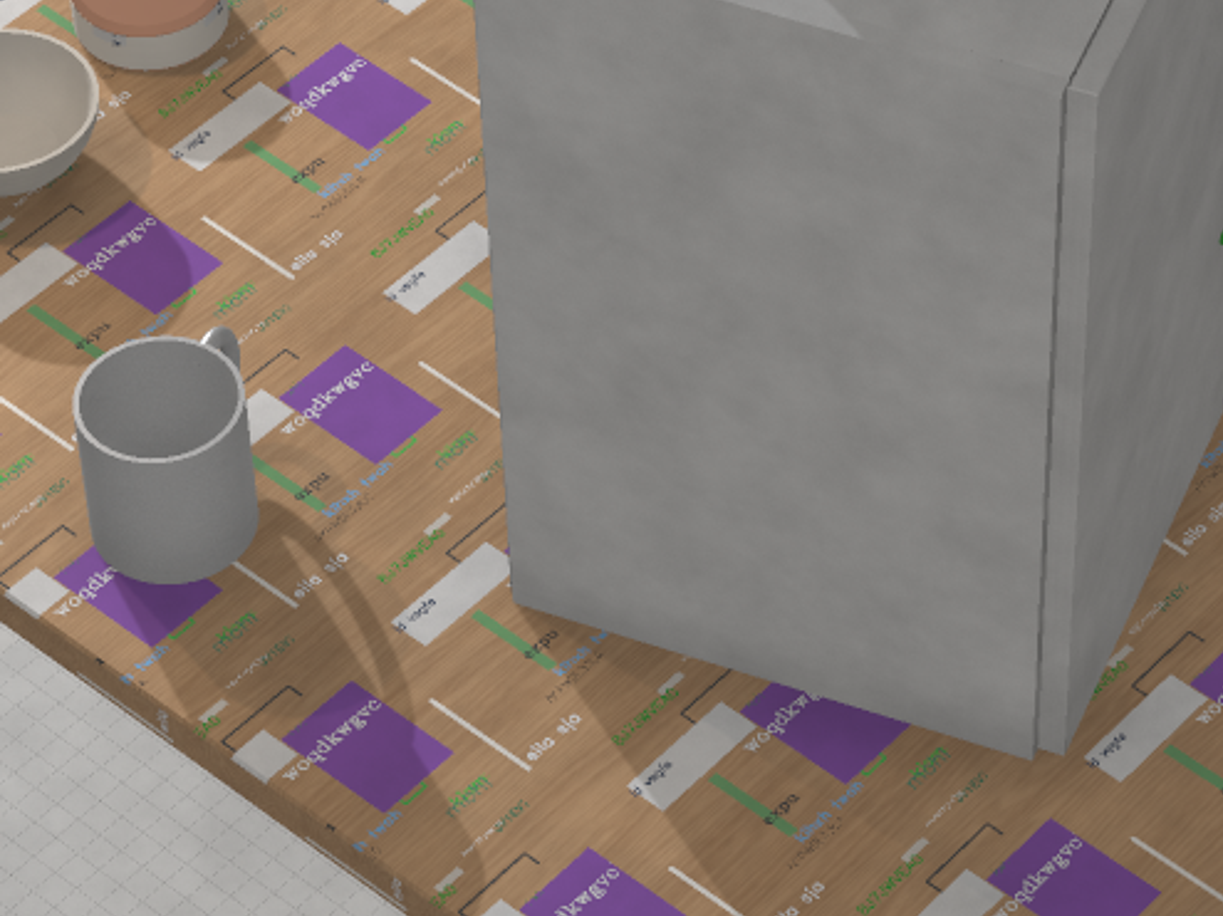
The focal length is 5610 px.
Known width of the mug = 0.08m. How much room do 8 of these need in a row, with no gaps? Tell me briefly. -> Going by the figure you gave, it's 0.64m.
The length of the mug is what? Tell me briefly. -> 0.12m end to end.
